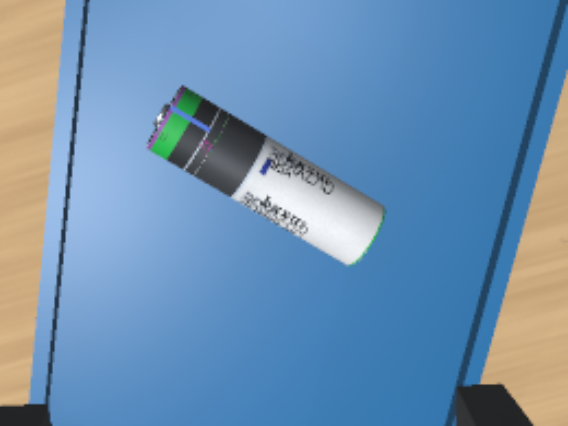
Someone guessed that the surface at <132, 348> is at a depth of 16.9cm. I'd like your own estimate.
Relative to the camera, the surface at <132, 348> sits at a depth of 28.3cm.
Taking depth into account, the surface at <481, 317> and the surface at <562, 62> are 8.2cm apart.
